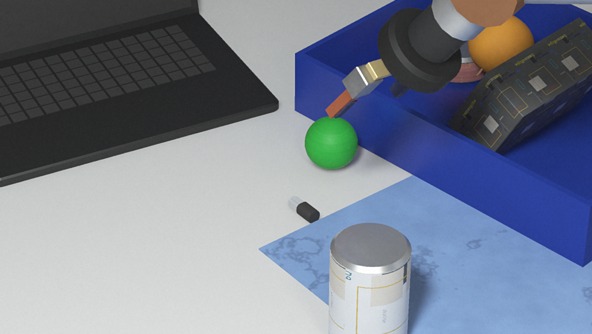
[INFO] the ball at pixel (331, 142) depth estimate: 1.85 meters
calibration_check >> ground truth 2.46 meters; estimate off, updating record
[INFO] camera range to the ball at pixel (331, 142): 2.46 meters
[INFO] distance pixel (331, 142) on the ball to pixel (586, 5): 0.65 meters
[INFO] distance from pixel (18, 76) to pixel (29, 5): 0.12 meters
